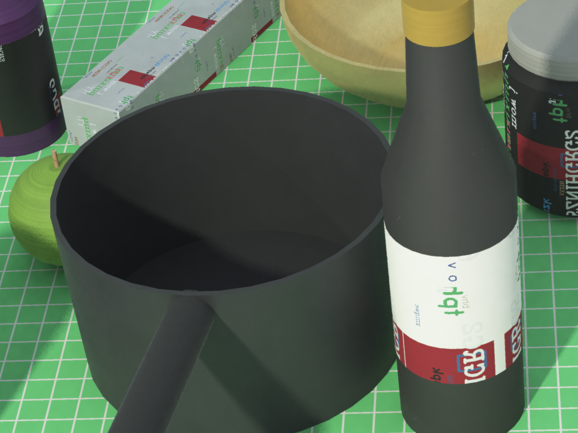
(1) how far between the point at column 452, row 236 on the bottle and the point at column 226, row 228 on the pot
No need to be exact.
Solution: 10 inches
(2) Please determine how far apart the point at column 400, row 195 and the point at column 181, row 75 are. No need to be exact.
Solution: 14 inches
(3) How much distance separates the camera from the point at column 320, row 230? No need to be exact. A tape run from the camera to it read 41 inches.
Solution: 41 inches
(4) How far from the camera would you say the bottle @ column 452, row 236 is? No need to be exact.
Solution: 33 inches
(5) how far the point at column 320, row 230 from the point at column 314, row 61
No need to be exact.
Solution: 5 inches
